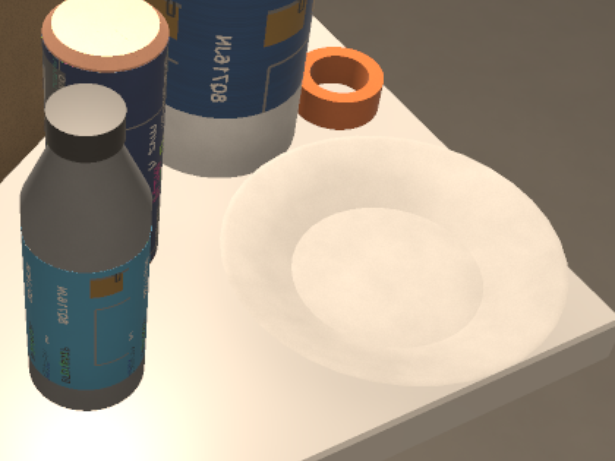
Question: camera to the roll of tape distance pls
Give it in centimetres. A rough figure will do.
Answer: 69

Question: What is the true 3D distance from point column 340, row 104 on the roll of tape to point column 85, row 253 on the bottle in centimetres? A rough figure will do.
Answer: 25

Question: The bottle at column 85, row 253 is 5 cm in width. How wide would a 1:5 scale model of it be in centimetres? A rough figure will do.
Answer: 1

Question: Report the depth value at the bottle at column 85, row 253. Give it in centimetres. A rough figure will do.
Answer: 50

